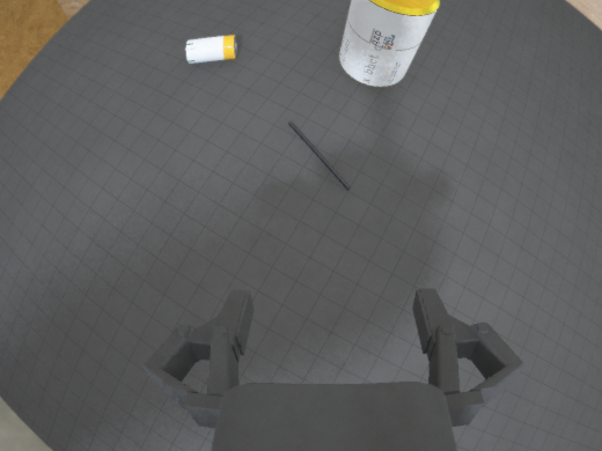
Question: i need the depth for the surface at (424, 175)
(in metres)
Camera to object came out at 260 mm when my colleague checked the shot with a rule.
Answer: 0.26

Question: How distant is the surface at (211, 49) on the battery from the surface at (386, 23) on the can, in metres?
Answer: 0.15

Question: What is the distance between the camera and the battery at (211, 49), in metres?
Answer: 0.261

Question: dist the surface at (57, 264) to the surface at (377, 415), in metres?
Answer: 0.278

